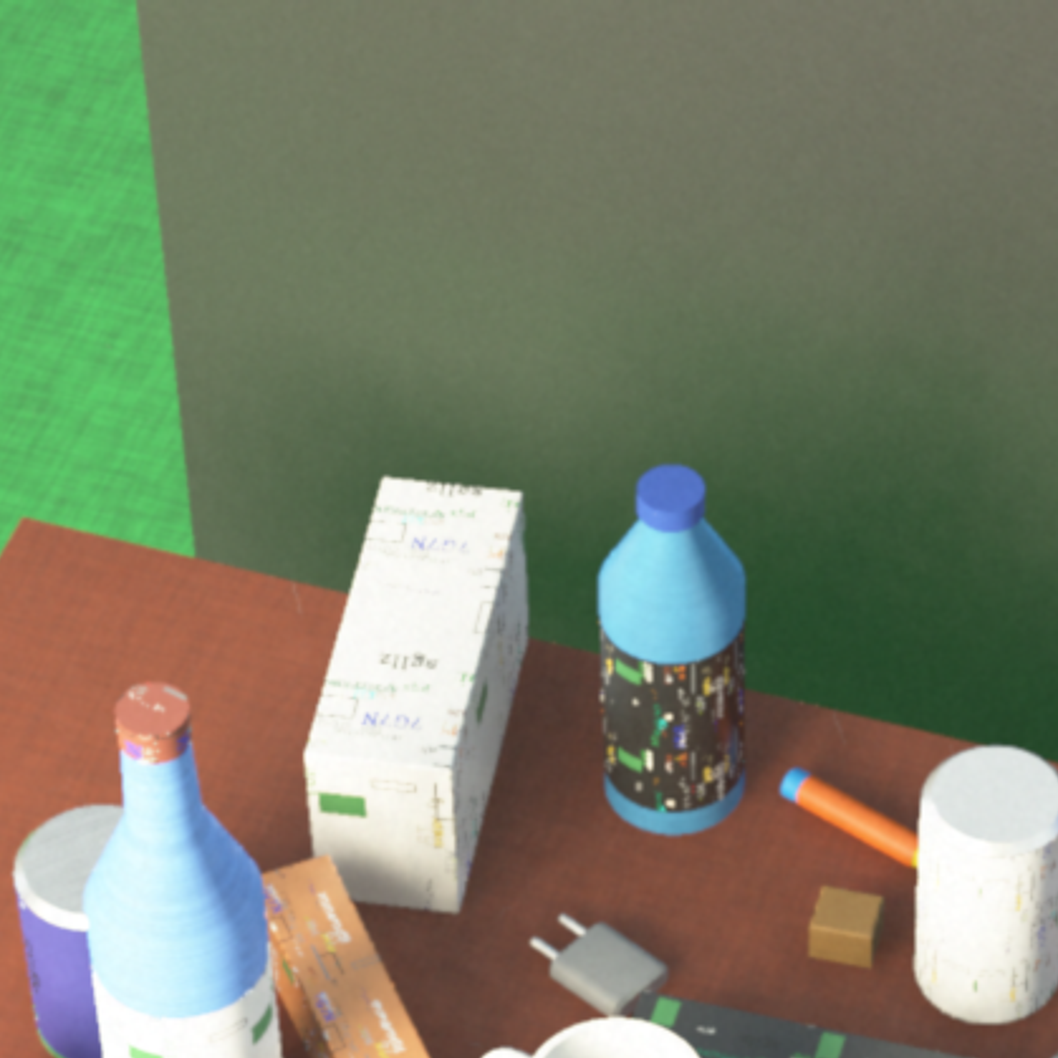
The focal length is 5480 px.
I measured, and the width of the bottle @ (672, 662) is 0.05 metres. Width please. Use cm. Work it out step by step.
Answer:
Physical span ≈ 5.0 cm (from the question)
No estimate is needed, so the answer is 5.0 cm.
